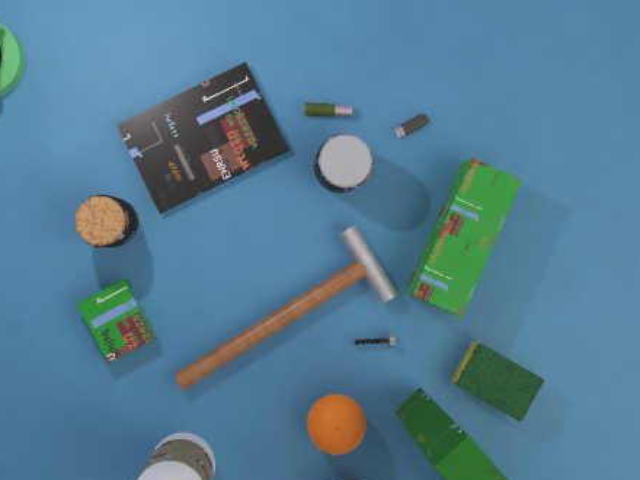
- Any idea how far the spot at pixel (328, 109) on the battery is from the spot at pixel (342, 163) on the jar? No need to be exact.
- ~11 cm
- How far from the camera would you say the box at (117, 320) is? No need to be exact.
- ~117 cm
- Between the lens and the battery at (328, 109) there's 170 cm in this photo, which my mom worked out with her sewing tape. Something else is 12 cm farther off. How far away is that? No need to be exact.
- 182 cm
